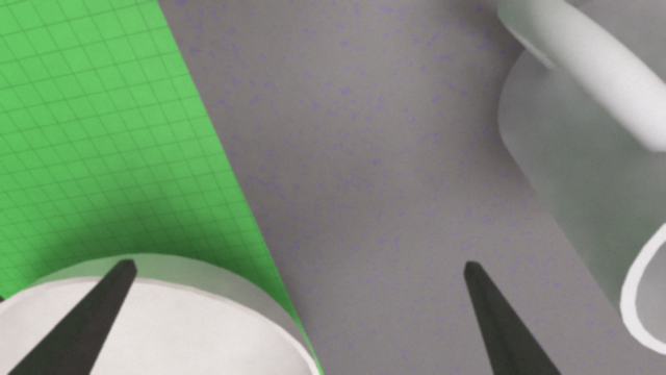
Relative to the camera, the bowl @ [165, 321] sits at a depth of 233 millimetres.
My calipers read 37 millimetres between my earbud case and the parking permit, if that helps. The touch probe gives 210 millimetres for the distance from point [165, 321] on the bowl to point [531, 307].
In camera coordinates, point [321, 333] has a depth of 250 millimetres.
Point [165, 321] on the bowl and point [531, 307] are 210 millimetres apart.
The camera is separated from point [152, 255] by 179 millimetres.
